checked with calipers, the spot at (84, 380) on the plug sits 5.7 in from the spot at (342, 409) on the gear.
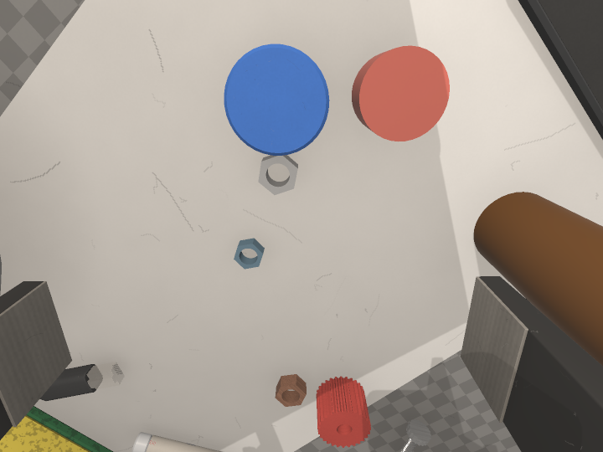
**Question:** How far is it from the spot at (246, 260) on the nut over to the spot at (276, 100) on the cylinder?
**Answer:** 3.2 in.

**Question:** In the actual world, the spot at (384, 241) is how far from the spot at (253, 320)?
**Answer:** 3.3 in.

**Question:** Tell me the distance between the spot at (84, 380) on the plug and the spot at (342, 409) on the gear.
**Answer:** 5.7 in.

